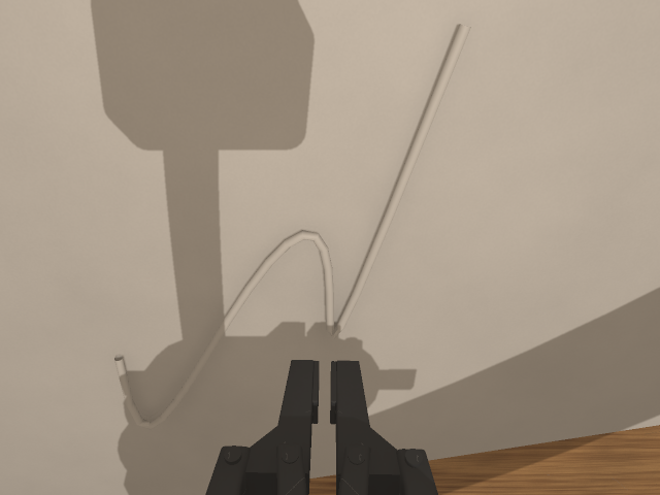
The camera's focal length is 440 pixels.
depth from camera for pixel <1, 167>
It's roughly 136 mm from the lens.
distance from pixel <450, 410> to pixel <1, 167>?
roughly 204 mm
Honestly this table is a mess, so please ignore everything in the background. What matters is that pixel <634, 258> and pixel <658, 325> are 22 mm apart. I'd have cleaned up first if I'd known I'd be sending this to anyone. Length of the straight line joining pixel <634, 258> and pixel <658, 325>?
22 mm
